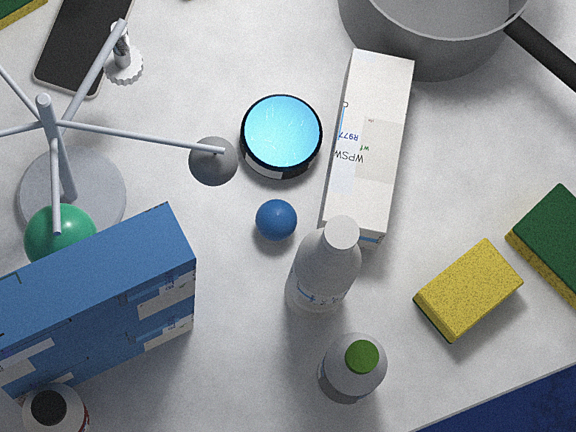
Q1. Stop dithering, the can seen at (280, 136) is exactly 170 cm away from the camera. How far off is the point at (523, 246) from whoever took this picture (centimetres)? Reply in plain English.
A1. 169.9 cm from the camera.

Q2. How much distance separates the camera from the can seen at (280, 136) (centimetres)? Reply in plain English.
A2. It's 170 cm away.

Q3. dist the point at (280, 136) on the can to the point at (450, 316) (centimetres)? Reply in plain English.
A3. I get 34.3 cm.

